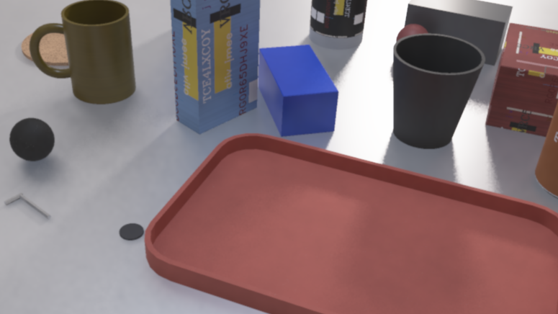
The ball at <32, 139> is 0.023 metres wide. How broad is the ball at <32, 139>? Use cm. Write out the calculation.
Actual size ≈ 2.3 cm, as given
There's nothing to calculate: the width is 2.3 cm.
